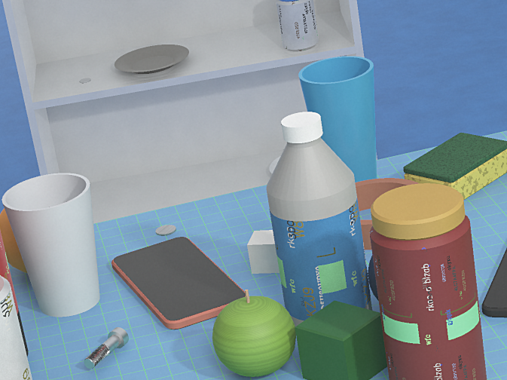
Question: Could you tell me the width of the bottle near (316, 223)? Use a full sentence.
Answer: The span of the bottle near (316, 223) from edge to edge is 0.07 m.

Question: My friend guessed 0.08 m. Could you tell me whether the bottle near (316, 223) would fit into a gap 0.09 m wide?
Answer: yes

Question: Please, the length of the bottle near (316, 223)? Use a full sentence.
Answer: Along its longest axis, the bottle near (316, 223) measures 0.15 m.

